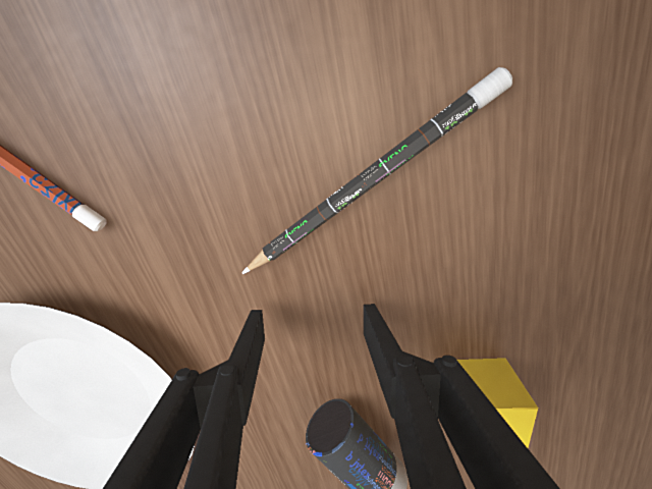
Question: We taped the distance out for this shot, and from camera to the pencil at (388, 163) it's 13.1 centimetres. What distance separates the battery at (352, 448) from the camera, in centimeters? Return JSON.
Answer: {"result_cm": 17.3}

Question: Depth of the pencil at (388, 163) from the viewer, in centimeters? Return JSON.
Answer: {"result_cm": 13.1}

